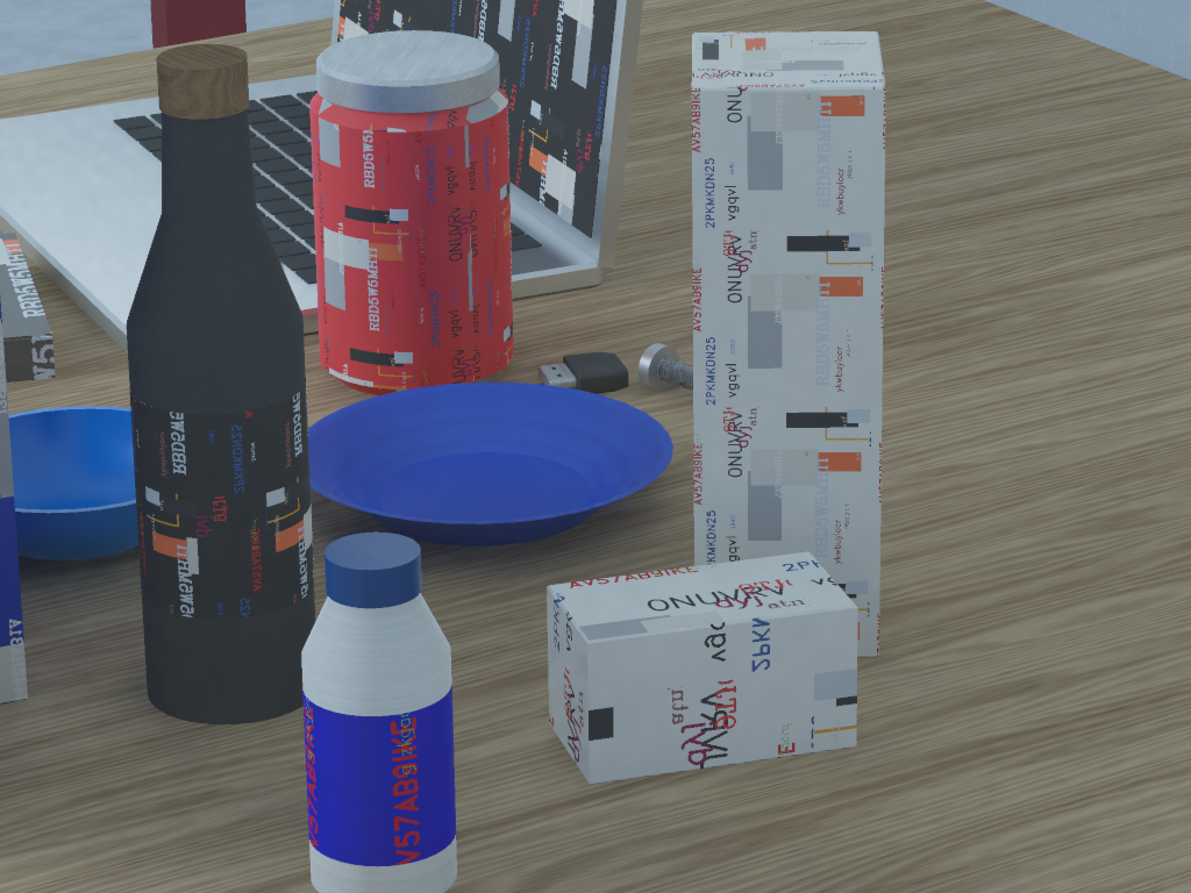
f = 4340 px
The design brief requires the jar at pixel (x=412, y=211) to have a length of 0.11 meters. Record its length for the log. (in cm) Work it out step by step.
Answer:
Depth ≈ 178.5 cm
Endpoints: (406, 30), (419, 386)
Size in the image = √((419 - 406)² + (386 - 30)²) = 356 px
Real size = depth · size in the image / focal length = 178.5 · 356 / 4340 = 14.6 cm
